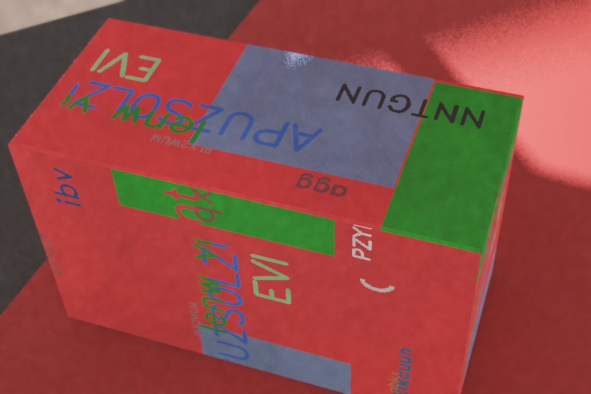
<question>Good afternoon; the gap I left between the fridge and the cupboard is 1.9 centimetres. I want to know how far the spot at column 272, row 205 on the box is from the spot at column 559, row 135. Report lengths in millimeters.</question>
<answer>Straight-line distance, the spot at column 272, row 205 on the box to the spot at column 559, row 135: 168 mm.</answer>
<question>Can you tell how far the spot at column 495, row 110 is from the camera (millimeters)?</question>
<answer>The camera is separated from the spot at column 495, row 110 by 254 mm.</answer>
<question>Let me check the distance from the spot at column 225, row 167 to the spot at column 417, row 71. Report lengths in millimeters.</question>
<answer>The direct distance between the spot at column 225, row 167 and the spot at column 417, row 71 works out to 169 mm.</answer>
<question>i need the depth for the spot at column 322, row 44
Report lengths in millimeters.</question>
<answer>The distance from the camera to the spot at column 322, row 44 is 404 mm.</answer>
